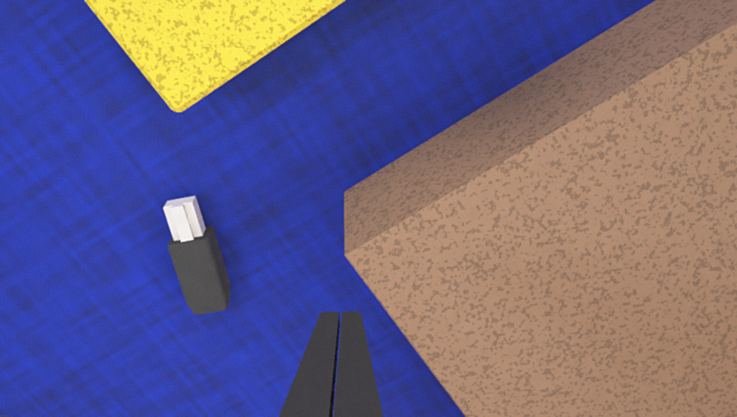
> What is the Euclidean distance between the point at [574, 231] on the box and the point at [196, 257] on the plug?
Around 14.4 cm.
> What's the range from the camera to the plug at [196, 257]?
27 cm, roughly.
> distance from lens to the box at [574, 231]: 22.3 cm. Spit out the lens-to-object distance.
No need to estimate: it's 22.3 cm.
